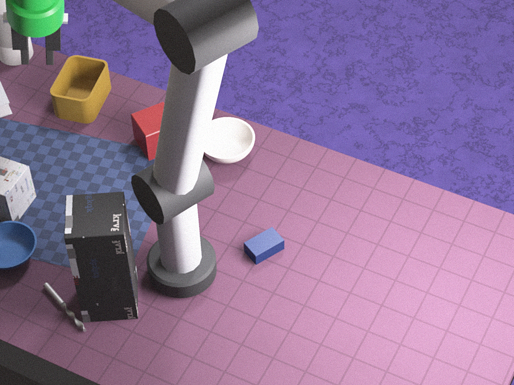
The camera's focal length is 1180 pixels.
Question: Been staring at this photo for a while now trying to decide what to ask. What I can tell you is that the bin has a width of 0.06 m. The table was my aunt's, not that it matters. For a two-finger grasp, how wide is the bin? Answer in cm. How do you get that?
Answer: Physical size ≈ 6.0 cm (your figure)
So the width is 6.0 cm.
